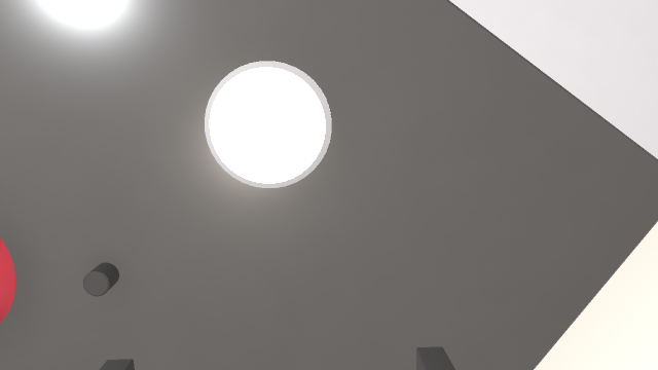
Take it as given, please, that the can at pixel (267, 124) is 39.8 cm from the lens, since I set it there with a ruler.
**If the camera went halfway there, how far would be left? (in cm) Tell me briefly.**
It works out to 19.9 cm.

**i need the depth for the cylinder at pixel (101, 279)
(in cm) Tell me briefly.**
It's 43.3 cm away.

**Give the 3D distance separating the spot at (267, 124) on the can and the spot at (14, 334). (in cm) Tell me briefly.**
It comes to 28.1 cm.

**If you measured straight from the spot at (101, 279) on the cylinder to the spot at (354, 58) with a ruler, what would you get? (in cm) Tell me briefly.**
It comes to 25.7 cm.

